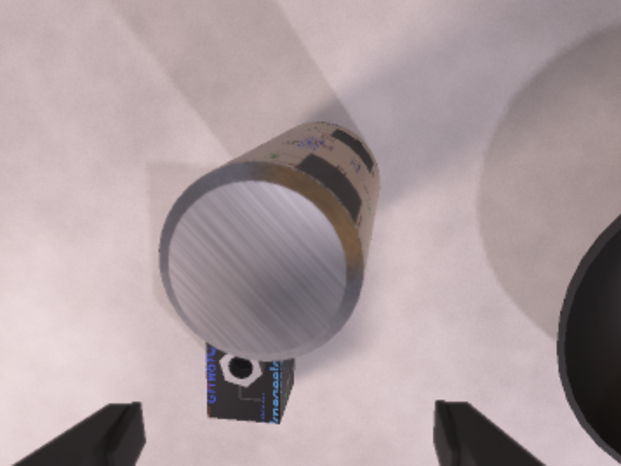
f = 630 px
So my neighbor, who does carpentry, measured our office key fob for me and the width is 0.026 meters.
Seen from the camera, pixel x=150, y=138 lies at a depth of 0.291 meters.
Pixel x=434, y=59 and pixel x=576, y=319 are 0.125 meters apart.
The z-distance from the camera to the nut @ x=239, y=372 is 0.265 meters.
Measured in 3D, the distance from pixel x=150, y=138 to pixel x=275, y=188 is 0.158 meters.
